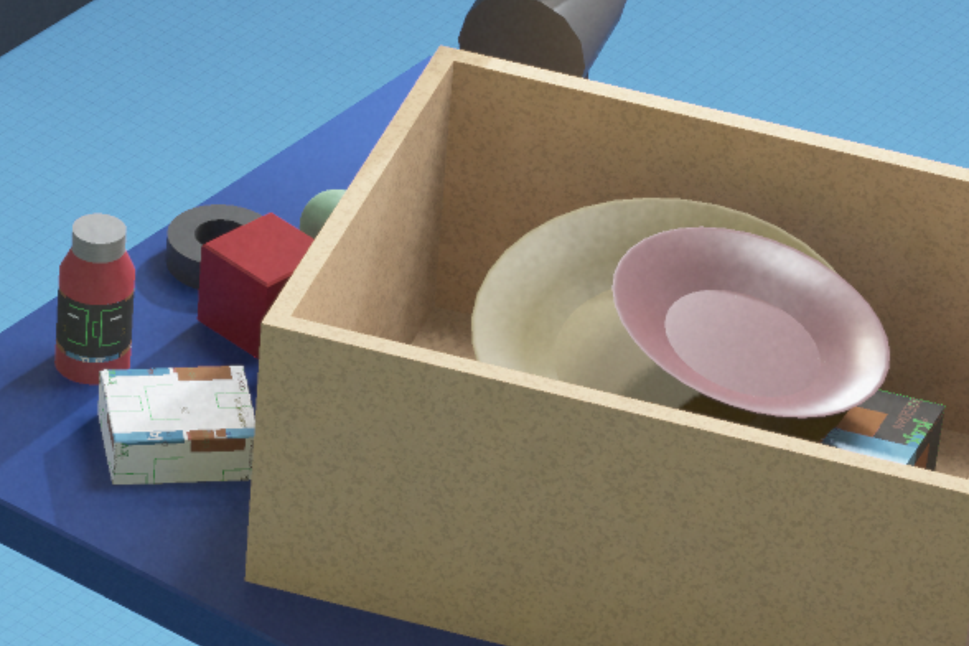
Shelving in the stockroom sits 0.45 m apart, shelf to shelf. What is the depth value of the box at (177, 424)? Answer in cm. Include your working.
True size ~ 8.4 cm
Endpoints: (101, 427), (255, 422)
Size in pixels = sqrt((255 - 101)**2 + (427 - 422)**2) = 154 px
Focal length ~ 8150 px
Distance = focal length * true size / size in pixels = 8150 * 8.4 / 154 = 444.5 cm
